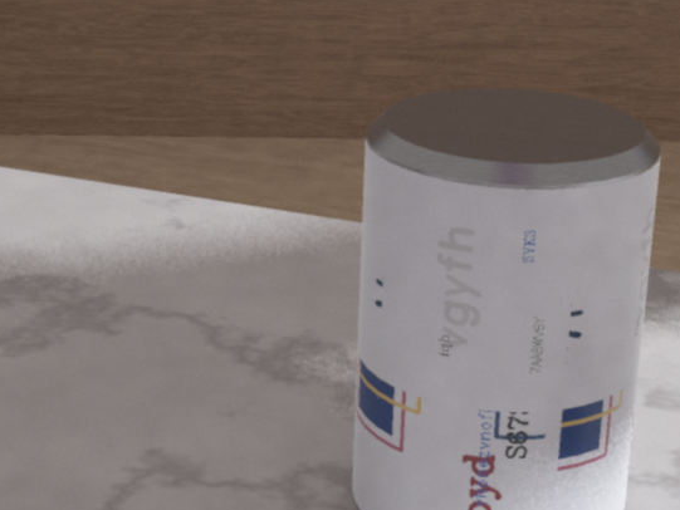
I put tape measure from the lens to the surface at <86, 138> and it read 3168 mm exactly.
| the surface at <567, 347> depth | 364 mm |
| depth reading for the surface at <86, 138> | 3168 mm |
